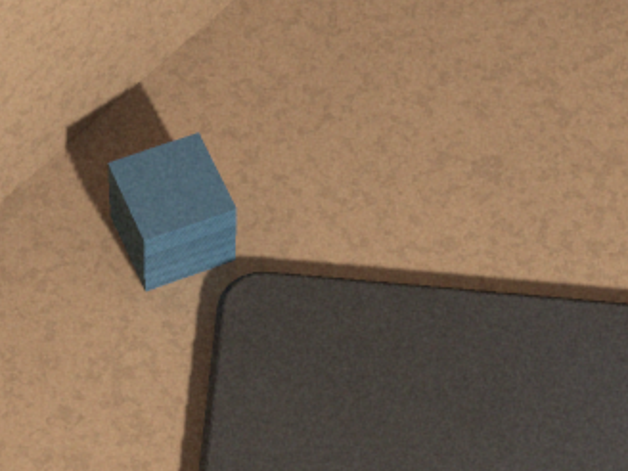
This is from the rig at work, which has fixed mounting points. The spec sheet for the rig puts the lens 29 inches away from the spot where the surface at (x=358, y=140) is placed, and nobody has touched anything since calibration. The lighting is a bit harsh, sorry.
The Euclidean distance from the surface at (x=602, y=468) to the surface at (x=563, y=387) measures 1 inch.
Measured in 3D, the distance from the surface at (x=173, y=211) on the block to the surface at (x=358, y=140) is 3 inches.
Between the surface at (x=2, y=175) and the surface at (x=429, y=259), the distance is 5 inches.
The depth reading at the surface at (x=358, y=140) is 29 inches.
